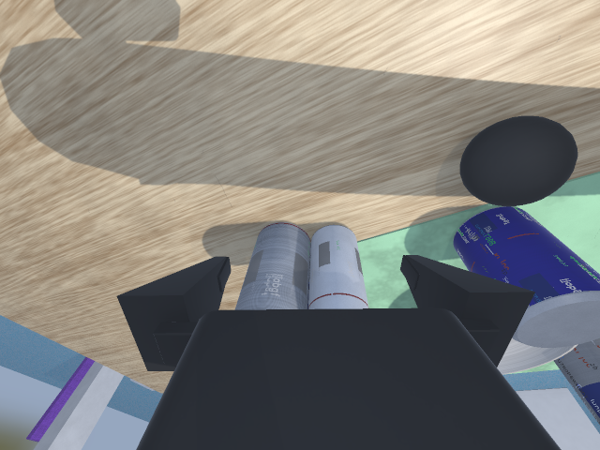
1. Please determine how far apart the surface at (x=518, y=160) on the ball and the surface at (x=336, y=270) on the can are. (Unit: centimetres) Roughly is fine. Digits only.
15
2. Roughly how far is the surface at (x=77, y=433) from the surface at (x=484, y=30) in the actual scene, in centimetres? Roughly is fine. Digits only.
154
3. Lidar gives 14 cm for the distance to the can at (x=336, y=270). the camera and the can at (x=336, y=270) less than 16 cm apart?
yes
